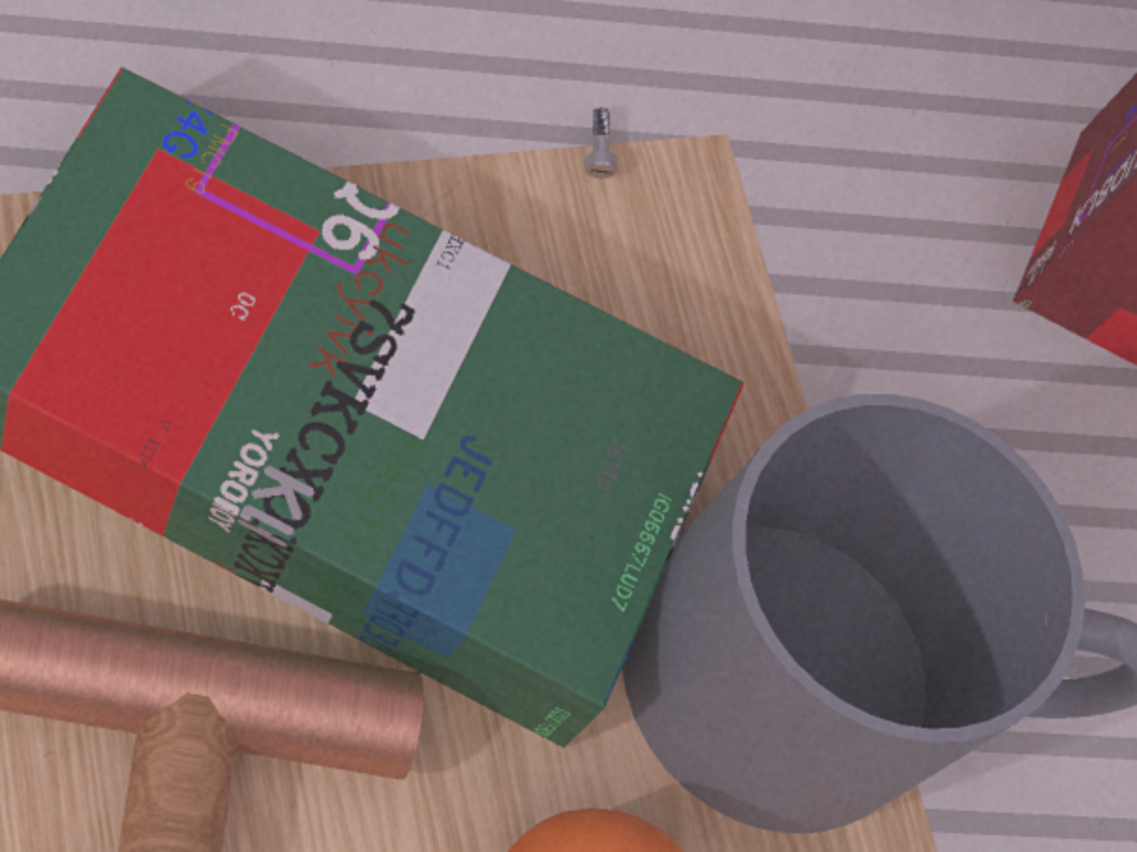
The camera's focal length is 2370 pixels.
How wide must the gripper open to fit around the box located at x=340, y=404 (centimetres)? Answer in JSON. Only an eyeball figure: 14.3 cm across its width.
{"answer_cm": 10.5}
